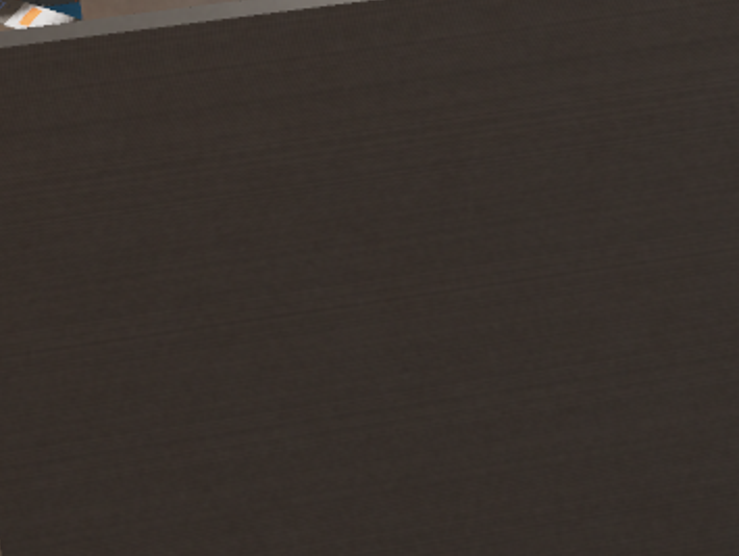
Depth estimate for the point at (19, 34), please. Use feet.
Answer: 6.2 feet
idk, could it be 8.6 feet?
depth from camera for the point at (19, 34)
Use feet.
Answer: 6.2 feet
